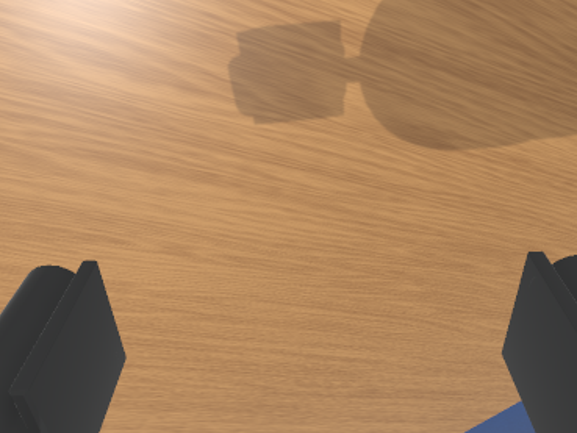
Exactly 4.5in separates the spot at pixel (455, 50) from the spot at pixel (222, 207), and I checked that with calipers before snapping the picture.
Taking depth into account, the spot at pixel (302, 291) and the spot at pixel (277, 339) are 2.3in apart.
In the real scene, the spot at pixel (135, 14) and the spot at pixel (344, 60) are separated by 2.8in, point to point.
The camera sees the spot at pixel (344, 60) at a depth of 7in.
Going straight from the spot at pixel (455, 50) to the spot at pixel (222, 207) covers 4.5in.
